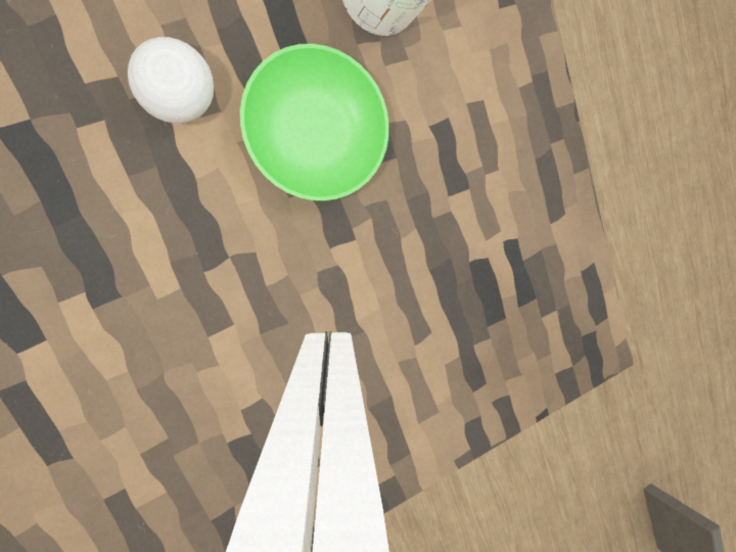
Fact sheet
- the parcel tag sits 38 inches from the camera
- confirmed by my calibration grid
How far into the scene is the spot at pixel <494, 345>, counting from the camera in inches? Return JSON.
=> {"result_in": 18.6}
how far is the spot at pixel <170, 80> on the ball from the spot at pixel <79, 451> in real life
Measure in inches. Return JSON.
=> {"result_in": 12}
